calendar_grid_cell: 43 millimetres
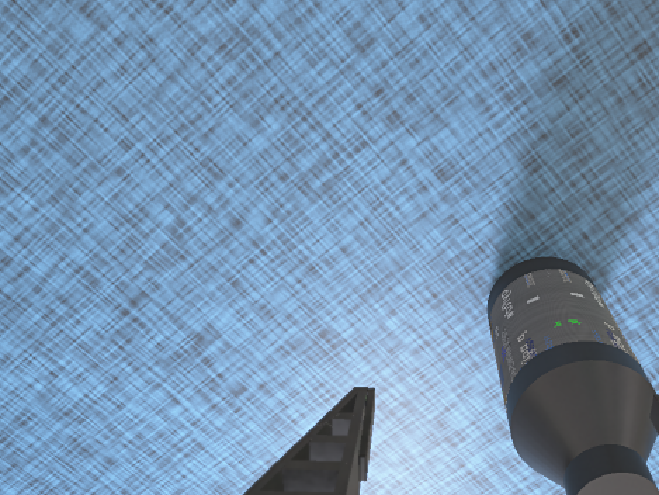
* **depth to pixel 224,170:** 311 millimetres
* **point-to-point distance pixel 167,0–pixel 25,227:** 140 millimetres
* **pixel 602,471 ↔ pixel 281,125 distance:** 203 millimetres
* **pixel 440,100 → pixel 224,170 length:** 112 millimetres
